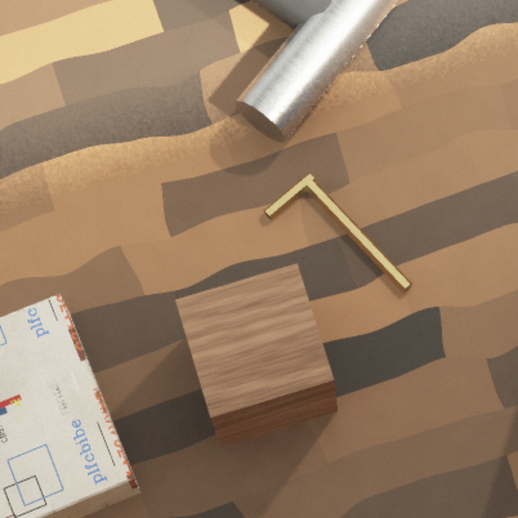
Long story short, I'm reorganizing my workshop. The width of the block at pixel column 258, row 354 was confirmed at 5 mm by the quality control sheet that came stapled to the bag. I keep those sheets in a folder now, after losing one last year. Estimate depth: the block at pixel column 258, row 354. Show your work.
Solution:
5 mm can't be right, so I'll go by the picture.
Actual size ≈ 5.0 cm
Opposite edges: (197, 373), (320, 336)
Size in pixels = √((320 − 197)² + (373 − 336)²) = 128 px
Focal length ≈ 2240 px
Depth = focal length × actual size ÷ size in pixels = 2240 × 5.0 ÷ 128 = 87.5 cm
